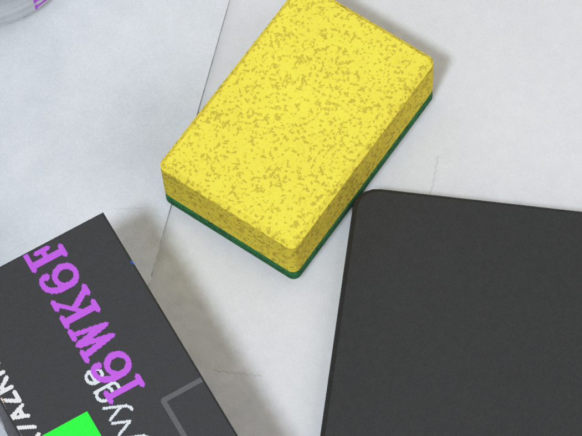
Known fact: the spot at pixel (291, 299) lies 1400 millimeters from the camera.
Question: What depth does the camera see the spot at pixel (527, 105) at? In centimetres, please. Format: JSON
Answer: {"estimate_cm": 144.2}

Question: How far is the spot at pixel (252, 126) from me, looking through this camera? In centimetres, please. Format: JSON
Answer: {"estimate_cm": 138.9}

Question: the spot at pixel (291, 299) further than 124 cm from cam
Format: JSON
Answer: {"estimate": true}

